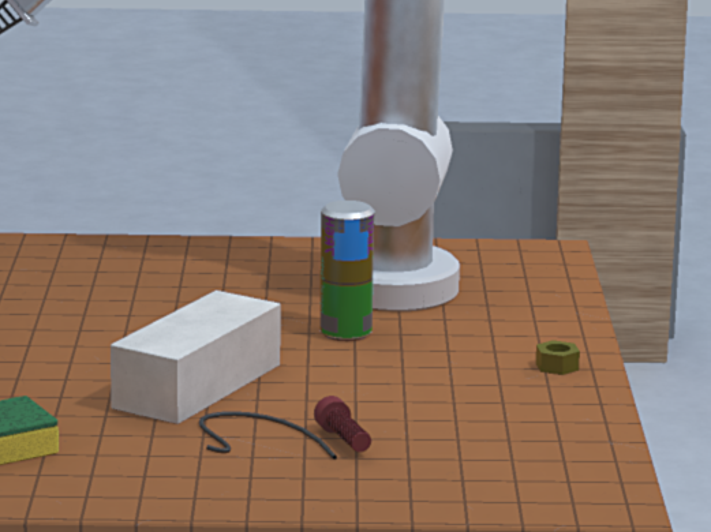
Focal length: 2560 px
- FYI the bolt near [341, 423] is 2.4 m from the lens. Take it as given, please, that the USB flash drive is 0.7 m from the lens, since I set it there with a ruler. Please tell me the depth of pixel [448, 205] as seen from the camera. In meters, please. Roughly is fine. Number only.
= 4.6
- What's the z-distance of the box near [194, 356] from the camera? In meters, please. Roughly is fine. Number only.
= 2.5
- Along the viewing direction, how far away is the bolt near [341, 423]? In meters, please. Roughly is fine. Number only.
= 2.4
